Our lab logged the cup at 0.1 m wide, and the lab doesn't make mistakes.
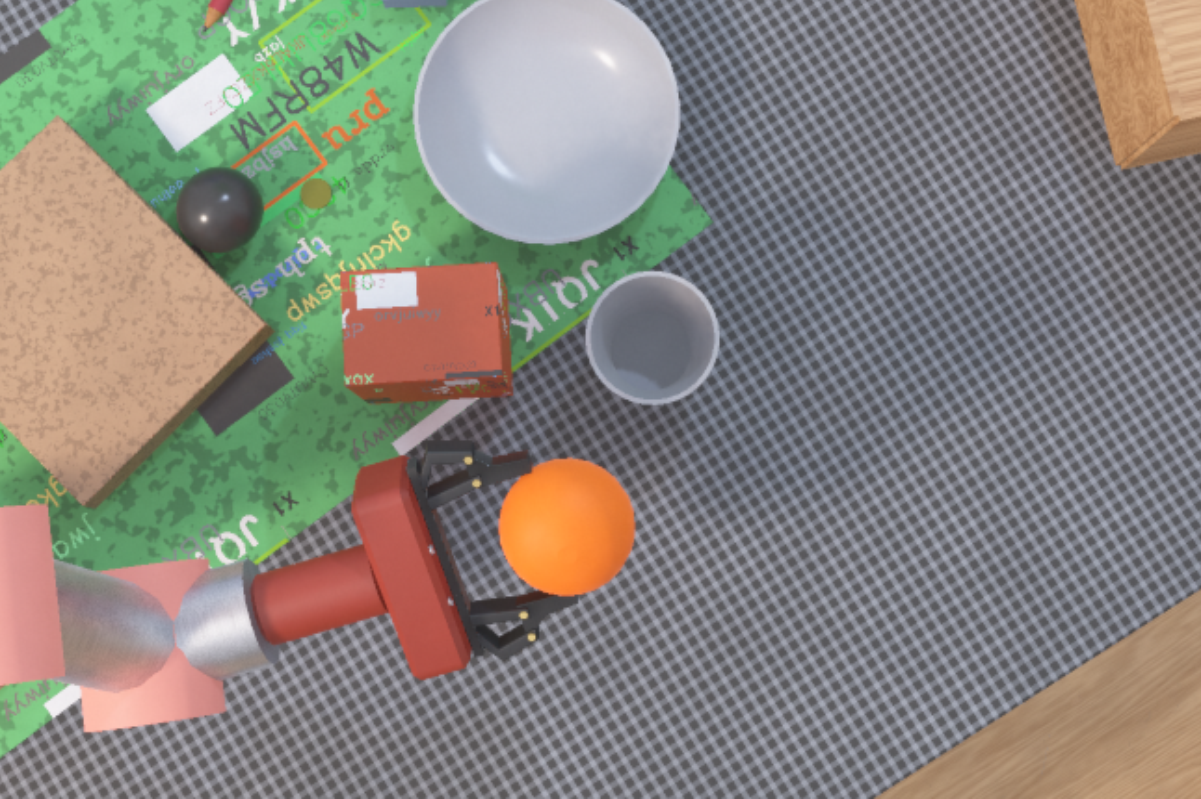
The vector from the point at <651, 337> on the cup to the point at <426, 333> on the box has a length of 0.25 m.
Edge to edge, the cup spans 0.1 m.
